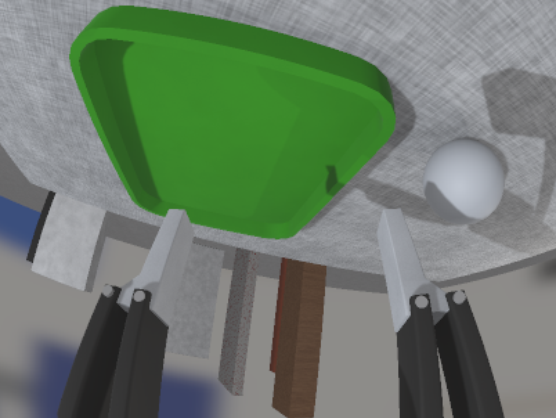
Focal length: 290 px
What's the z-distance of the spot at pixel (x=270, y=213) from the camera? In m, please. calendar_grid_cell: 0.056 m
The camera sees the spot at pixel (x=270, y=213) at a depth of 0.32 m.
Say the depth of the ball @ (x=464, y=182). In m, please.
The z-distance from the camera to the ball @ (x=464, y=182) is 0.14 m.
